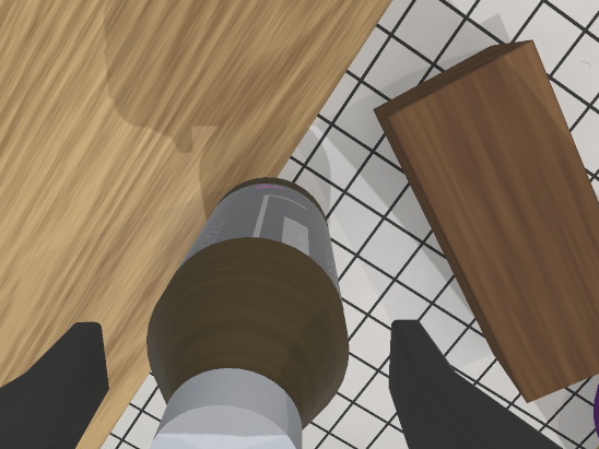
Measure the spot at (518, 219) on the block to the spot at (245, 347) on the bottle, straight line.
About 0.13 meters.
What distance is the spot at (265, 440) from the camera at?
About 0.1 meters.
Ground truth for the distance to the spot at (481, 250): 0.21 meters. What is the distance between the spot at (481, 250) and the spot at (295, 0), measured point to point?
About 0.13 meters.
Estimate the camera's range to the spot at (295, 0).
About 0.23 meters.
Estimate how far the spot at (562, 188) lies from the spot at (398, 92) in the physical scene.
About 0.08 meters.
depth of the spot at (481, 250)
0.21 meters.
